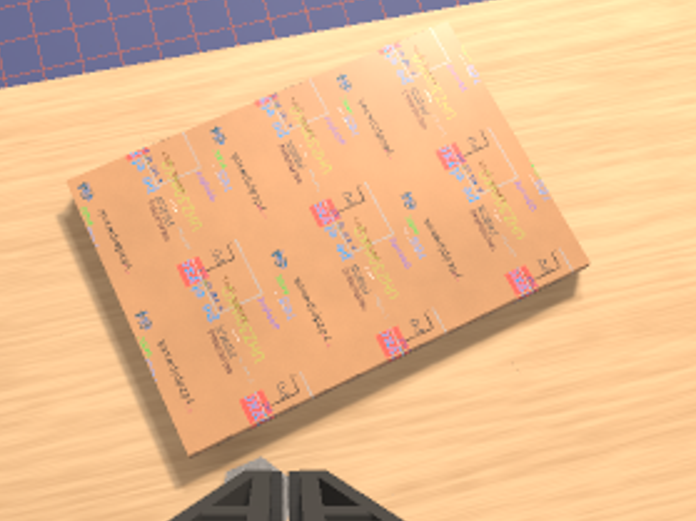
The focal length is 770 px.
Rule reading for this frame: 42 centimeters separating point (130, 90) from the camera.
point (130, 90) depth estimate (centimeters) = 42
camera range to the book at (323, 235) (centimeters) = 39.7
